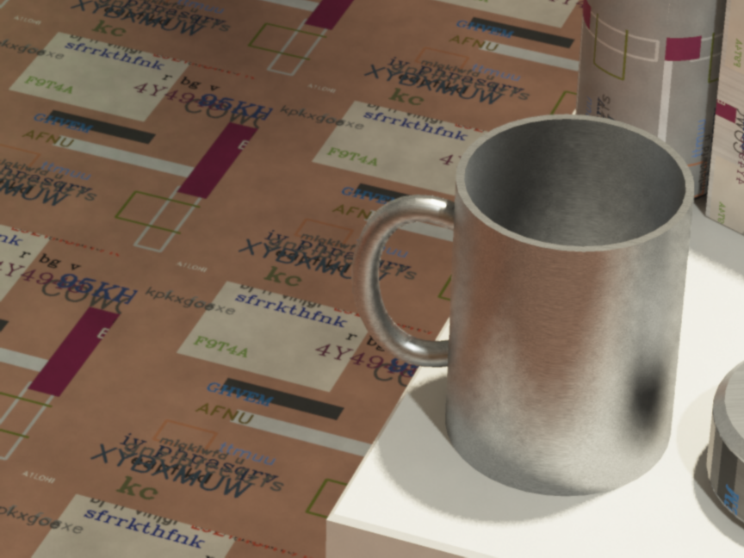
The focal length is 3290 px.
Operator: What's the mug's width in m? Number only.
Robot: 0.121
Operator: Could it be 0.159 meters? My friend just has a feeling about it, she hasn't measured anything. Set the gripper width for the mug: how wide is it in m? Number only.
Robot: 0.121
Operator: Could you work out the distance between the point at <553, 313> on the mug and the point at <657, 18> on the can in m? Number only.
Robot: 0.185
